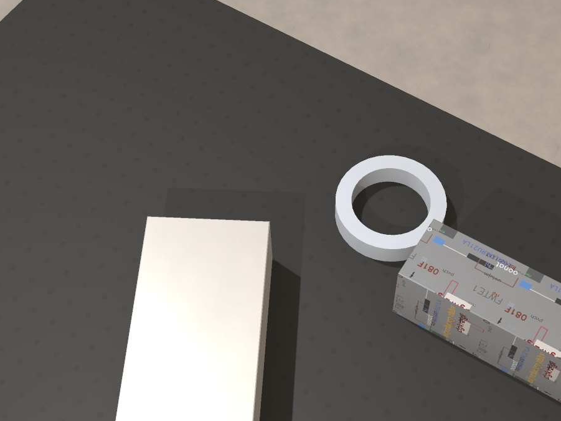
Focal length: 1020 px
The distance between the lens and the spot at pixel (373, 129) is 105.7 cm.
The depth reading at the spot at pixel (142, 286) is 89.1 cm.
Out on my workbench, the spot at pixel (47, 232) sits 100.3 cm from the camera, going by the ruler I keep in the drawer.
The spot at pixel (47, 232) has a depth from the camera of 100.3 cm.
